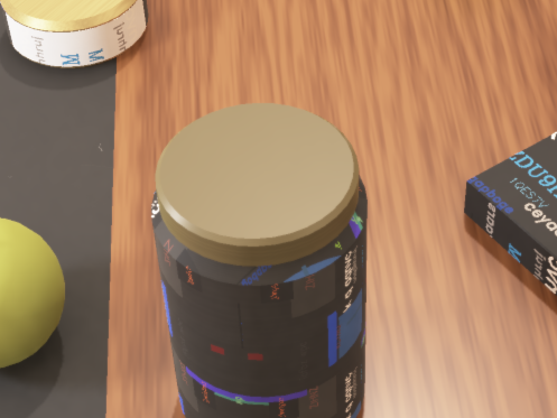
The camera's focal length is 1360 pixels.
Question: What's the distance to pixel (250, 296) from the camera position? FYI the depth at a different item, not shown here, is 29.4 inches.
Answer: 20.2 inches from the camera.

